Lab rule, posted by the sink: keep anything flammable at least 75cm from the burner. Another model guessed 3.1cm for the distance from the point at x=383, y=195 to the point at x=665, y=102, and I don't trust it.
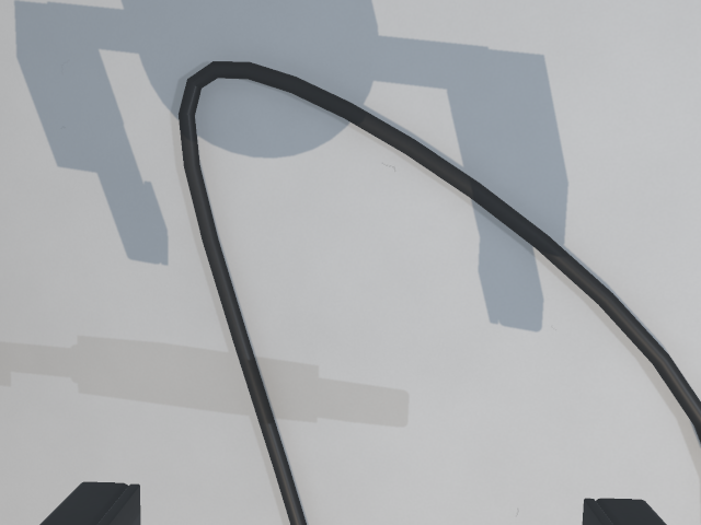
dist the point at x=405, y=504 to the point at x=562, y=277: 8.4cm
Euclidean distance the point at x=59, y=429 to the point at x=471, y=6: 19cm
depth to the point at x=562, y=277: 17.2cm
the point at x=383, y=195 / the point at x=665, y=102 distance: 7.8cm
